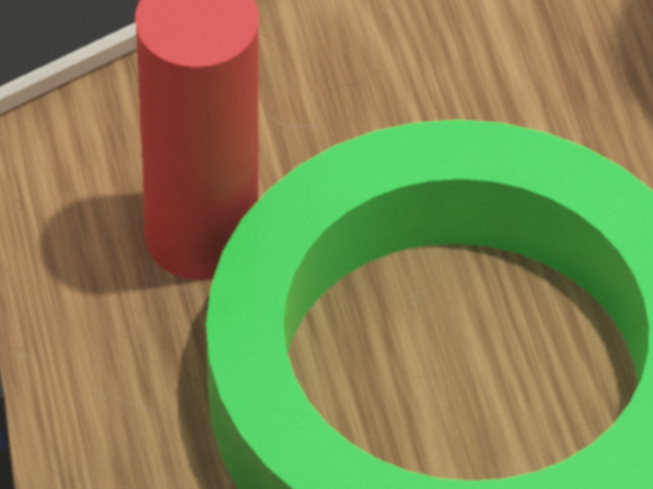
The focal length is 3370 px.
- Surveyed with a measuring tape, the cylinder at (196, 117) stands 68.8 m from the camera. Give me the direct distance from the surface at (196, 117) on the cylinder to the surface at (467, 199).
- My estimate is 7.2 centimeters.
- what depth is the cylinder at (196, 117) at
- Roughly 68.8 centimeters. The 68.8 m figure must have the wrong number or unit.
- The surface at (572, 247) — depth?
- Roughly 72.8 centimeters.
